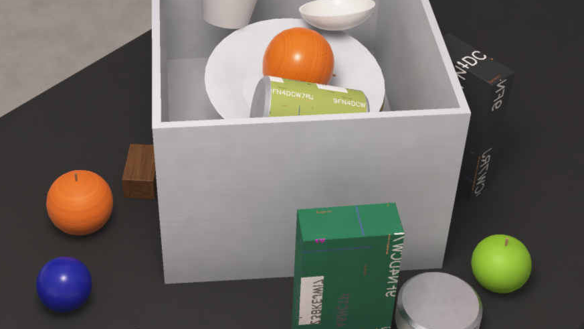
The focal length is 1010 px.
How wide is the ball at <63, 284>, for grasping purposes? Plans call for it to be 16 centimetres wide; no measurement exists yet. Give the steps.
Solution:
Depth ≈ 102.3 cm
Opposite edges: (36, 284), (91, 284)
Size in the image = 91 - 36 = 55 px
Physical size = depth * size in the image / focal length = 102.3 * 55 / 1010 = 5.6 cm
